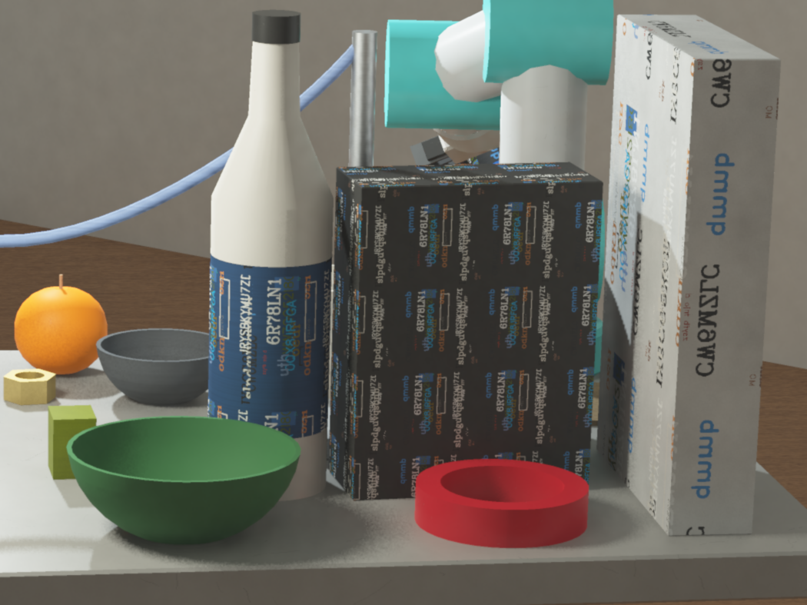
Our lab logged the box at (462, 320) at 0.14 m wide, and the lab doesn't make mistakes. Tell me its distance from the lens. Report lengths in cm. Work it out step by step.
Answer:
Actual size = 14.0 cm (as stated)
Edges: (332, 327), (594, 334)
Size in the image = √((594 − 332)² + (334 − 327)²) = 262 px
Focal length ≈ 2930 px
Distance = focal length × actual size / size in the image = 2930 × 14.0 / 262 = 156.6 cm
